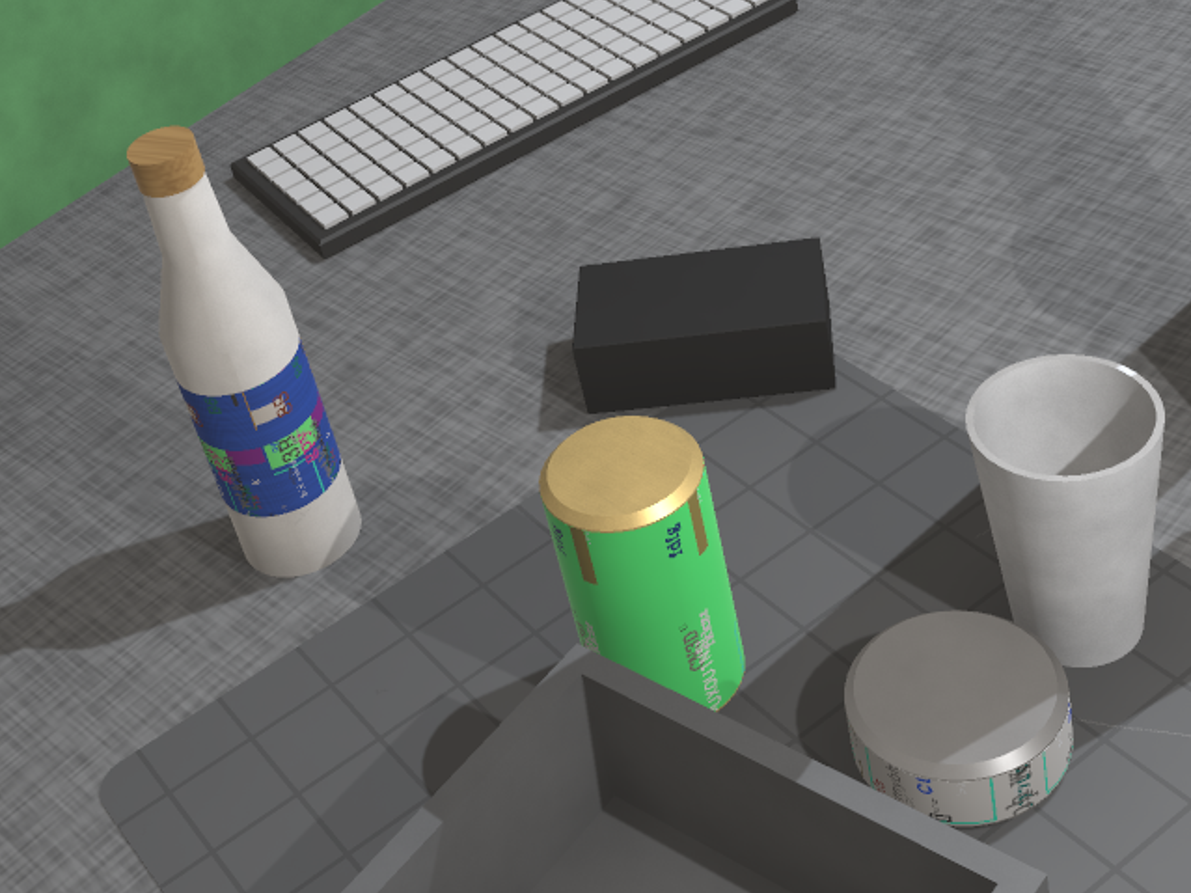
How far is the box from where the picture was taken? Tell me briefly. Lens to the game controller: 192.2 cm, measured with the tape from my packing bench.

I'd estimate 96.3 cm.

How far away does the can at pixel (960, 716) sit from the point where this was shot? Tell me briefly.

Maybe 74.9 cm.

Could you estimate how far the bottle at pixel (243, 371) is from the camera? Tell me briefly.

Somewhere near 88 cm.

